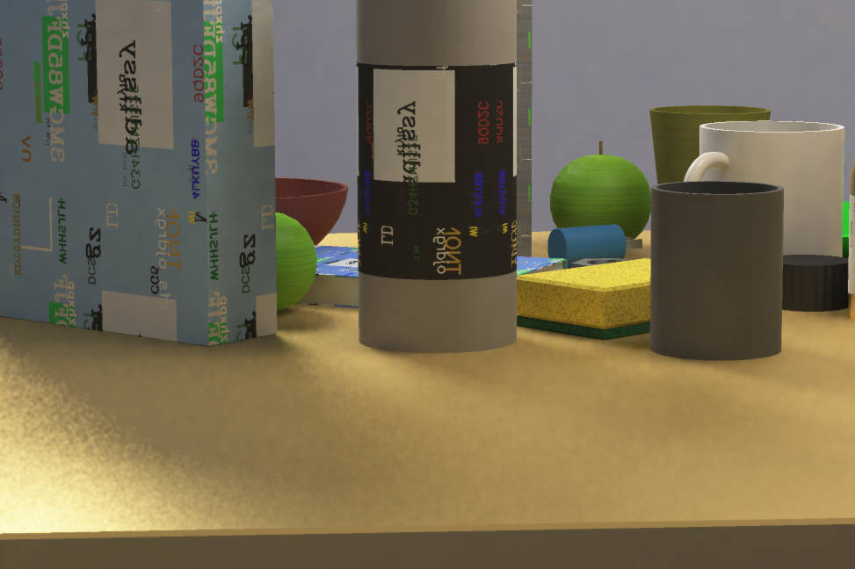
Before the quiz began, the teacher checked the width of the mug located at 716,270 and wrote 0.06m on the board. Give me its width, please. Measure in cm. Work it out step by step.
Physical size ≈ 6.0 cm, as given
No estimate is needed, so the answer is 6.0 cm.
